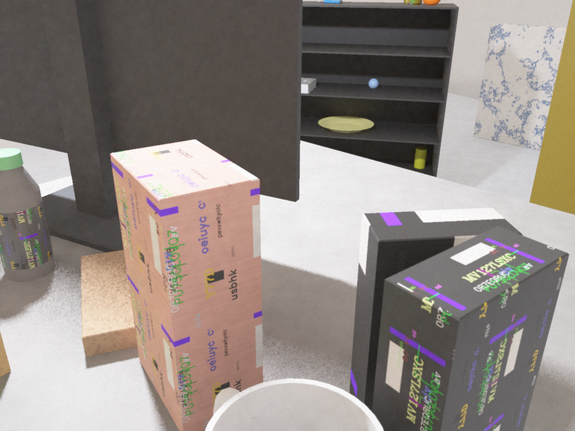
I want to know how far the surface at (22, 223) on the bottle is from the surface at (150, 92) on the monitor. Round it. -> ~20 centimeters
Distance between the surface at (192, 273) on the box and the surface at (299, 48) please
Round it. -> ~27 centimeters
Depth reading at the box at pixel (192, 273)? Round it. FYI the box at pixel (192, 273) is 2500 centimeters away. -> About 32 centimeters, going by the photo. Is 2500 centimeters a typo?
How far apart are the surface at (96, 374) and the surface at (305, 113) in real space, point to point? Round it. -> ~198 centimeters
